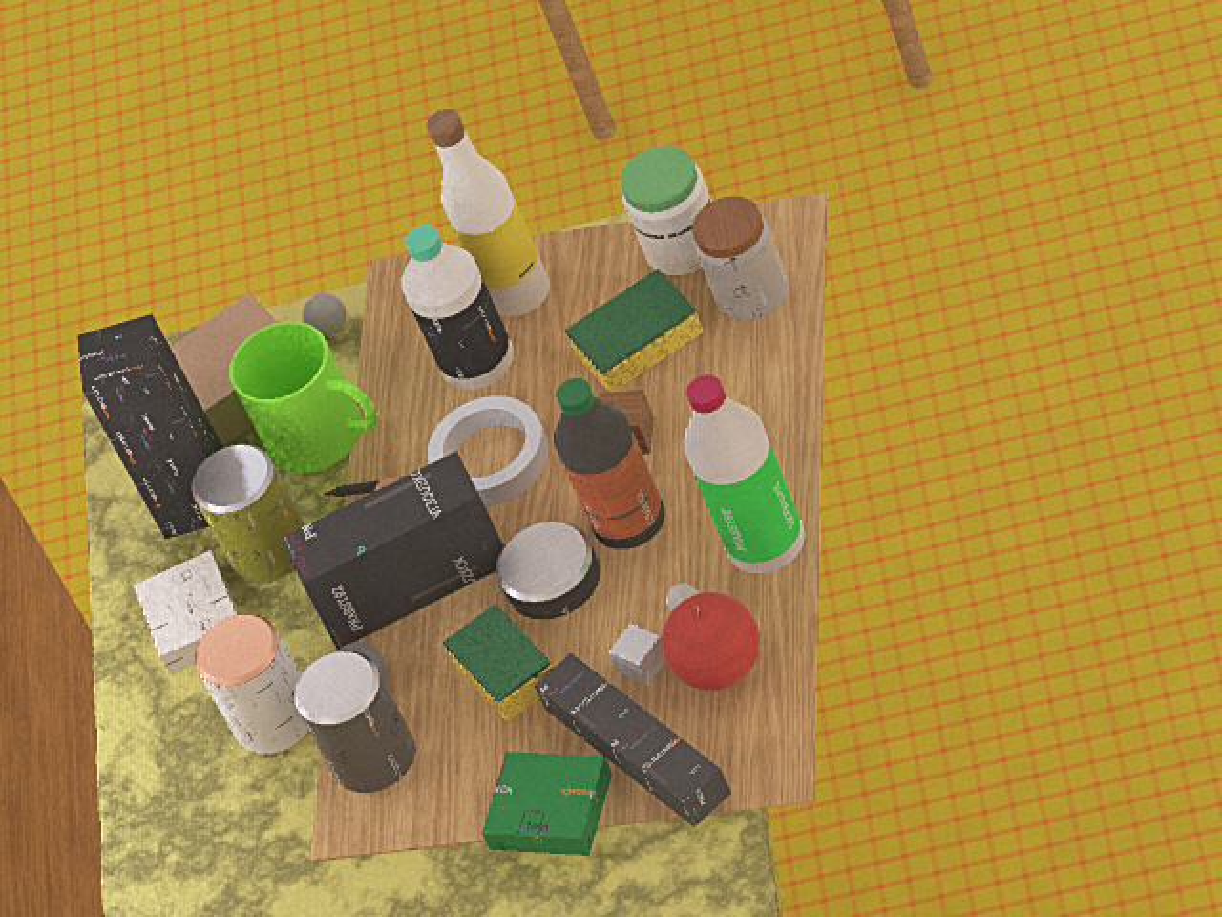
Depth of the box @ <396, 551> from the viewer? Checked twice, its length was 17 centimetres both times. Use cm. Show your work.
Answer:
Real size = 17.0 cm (given)
Opposite edges: (308, 595), (484, 507)
Size in the image = √((484 − 308)² + (595 − 507)²) = 197 px
Focal length ≈ 4870 px
Depth = focal length × real size / size in the image = 4870 × 17.0 / 197 = 420.3 cm
